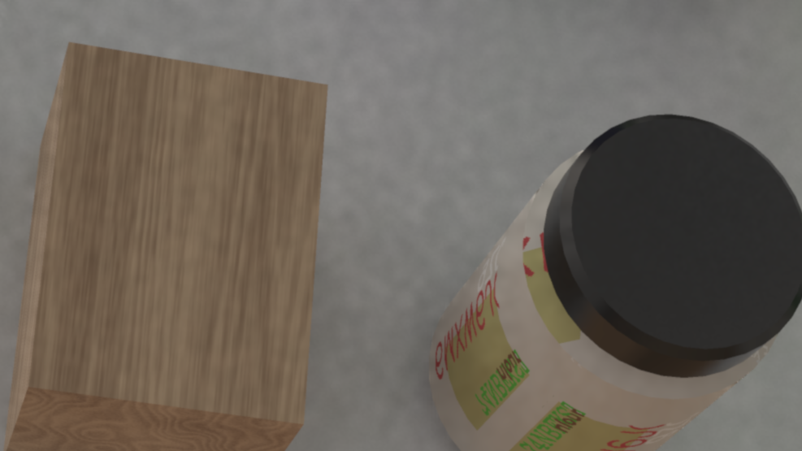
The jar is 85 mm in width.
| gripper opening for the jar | 85 mm |
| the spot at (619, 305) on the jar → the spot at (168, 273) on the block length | 142 mm |
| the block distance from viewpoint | 726 mm |
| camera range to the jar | 685 mm |
